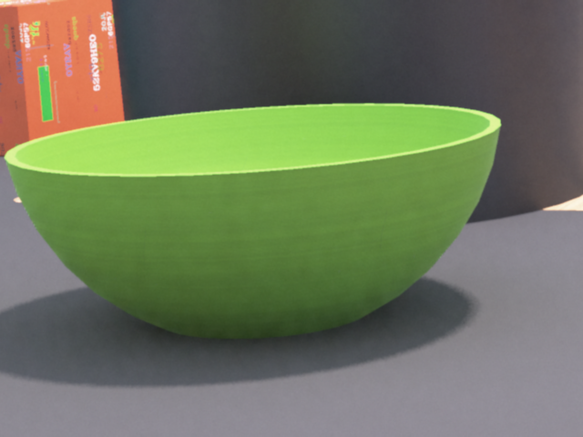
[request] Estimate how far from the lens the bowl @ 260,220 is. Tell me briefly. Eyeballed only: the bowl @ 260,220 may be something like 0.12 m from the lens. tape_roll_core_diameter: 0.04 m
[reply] Roughly 0.5 m from the viewpoint.
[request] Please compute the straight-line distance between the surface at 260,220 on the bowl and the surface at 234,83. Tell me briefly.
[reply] About 0.21 m.
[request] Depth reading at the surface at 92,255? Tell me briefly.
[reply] Estimated at 0.53 m.
